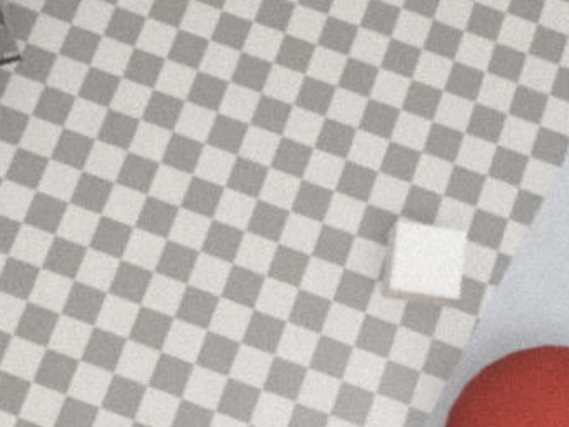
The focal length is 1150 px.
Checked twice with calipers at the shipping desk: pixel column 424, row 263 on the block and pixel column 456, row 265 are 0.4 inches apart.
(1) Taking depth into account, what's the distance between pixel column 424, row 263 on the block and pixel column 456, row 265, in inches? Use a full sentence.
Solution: Measured in 3D, the distance from pixel column 424, row 263 on the block to pixel column 456, row 265 is 0.4 inches.
